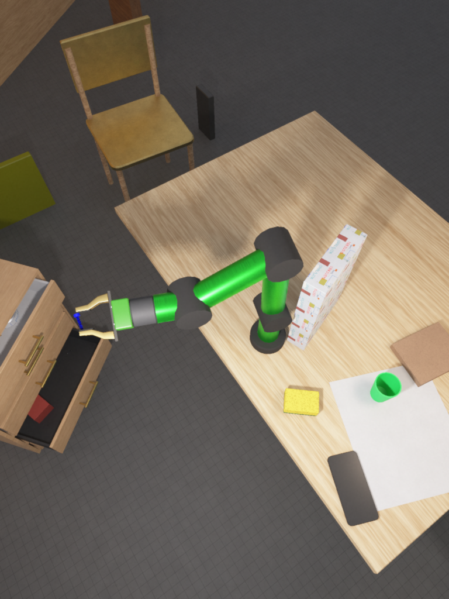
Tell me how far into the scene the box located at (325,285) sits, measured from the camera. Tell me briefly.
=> Estimated at 946 mm.
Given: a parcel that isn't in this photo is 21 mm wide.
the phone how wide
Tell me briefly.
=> Just about 77 mm.
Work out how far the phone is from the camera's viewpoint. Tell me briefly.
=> 1028 mm, roughly.
